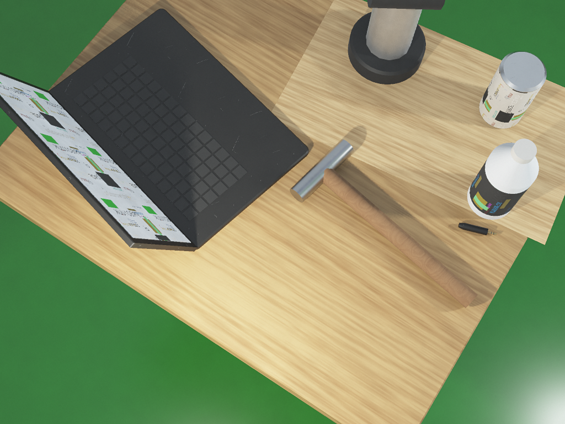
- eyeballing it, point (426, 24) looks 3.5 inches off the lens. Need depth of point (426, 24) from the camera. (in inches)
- 92.9 inches.
